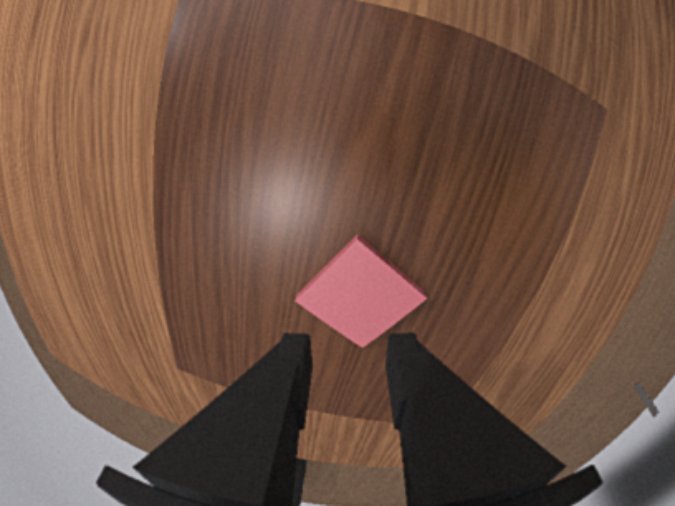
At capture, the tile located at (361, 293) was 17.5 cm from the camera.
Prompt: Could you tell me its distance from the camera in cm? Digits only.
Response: 17.5

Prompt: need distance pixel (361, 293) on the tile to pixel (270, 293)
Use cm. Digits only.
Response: 6.2

